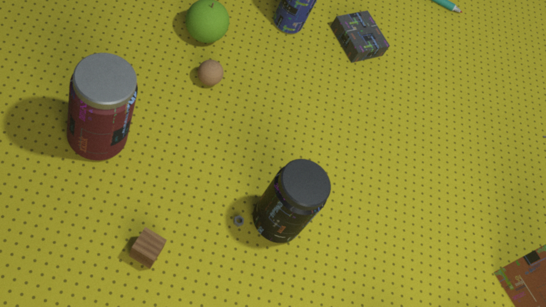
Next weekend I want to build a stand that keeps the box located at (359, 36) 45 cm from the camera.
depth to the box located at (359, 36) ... 106 cm
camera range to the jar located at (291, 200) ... 76 cm
